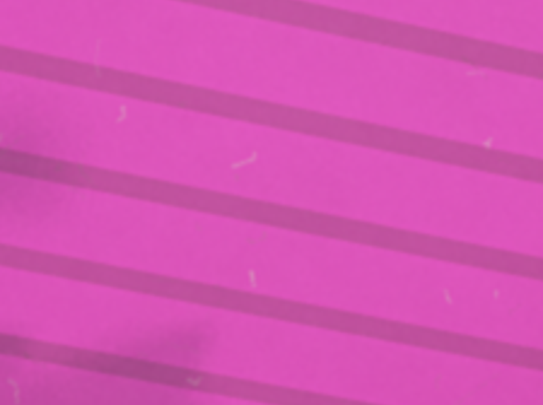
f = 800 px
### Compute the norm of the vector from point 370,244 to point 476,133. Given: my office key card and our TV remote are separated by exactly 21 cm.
3.9 cm

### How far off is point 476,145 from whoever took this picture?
21 cm

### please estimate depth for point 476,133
21 cm

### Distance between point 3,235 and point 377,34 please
10.8 cm

